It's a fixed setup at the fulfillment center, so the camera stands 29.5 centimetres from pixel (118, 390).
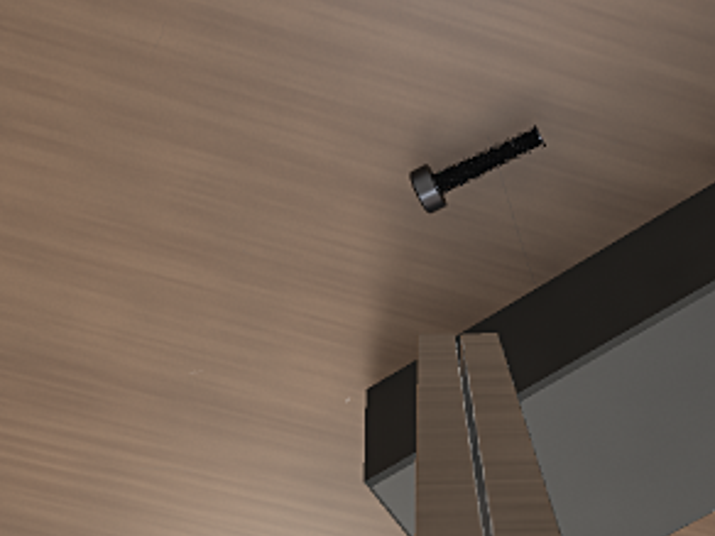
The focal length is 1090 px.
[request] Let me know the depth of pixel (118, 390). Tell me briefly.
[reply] Depth: 29.5 centimetres.
